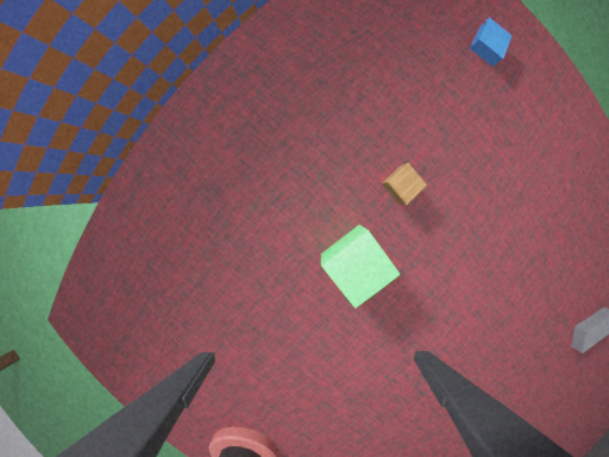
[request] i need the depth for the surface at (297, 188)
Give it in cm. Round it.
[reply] Approximately 25 cm.
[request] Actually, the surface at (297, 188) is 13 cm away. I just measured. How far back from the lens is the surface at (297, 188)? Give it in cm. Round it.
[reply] 13 cm.
